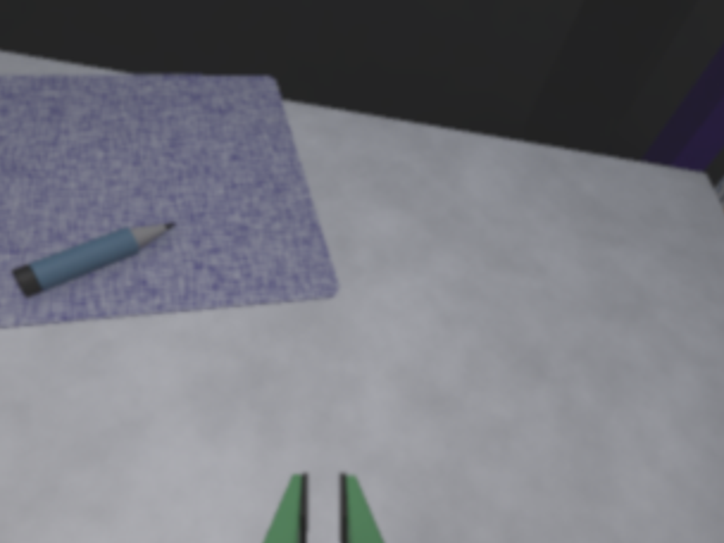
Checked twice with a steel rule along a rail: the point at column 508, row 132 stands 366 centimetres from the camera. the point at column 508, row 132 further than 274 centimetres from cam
yes
